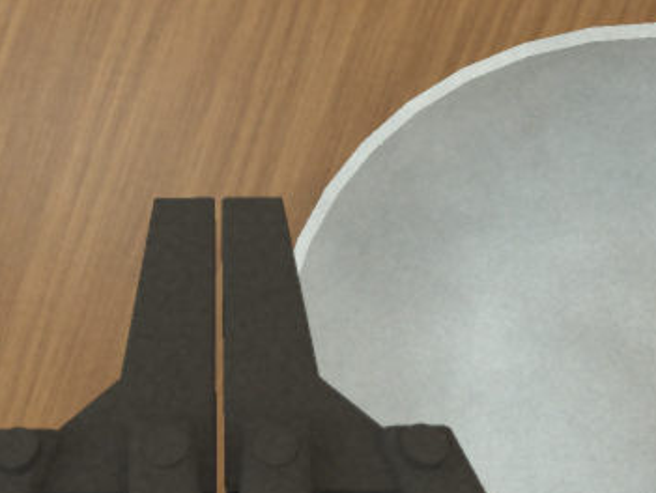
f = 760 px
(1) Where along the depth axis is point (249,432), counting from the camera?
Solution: 80 millimetres
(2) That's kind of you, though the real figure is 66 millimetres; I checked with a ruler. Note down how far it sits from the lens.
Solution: 66 millimetres
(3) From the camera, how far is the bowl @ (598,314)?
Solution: 186 millimetres
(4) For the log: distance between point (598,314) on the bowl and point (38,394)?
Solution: 150 millimetres
